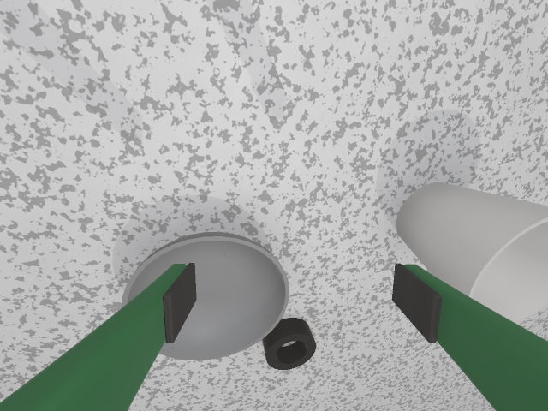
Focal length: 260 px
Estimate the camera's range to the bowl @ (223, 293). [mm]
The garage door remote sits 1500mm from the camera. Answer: 219
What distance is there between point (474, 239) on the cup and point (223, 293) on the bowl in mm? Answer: 185
